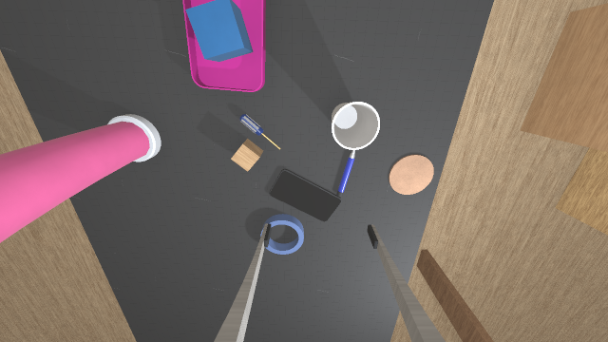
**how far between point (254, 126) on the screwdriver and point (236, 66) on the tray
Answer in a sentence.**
The direct distance between point (254, 126) on the screwdriver and point (236, 66) on the tray works out to 105 millimetres.

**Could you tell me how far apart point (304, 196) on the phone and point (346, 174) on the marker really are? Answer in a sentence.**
Measured point to point, point (304, 196) on the phone and point (346, 174) on the marker are 102 millimetres apart.

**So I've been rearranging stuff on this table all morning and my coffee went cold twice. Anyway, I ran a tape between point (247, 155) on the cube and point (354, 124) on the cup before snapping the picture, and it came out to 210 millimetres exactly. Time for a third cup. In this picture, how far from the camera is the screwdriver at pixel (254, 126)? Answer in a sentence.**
The distance from the camera to the screwdriver at pixel (254, 126) is 403 millimetres.

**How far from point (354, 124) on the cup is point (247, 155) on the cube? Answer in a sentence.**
The Euclidean distance from point (247, 155) on the cube to point (354, 124) on the cup measures 210 millimetres.

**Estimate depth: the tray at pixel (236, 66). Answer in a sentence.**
The depth at the tray at pixel (236, 66) is 375 millimetres.

